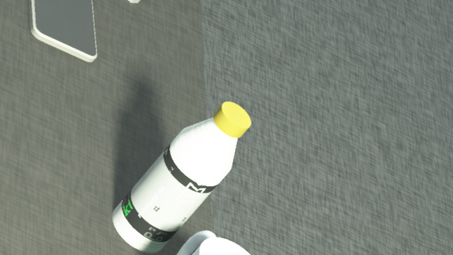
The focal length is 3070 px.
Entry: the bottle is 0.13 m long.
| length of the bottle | 0.13 m |
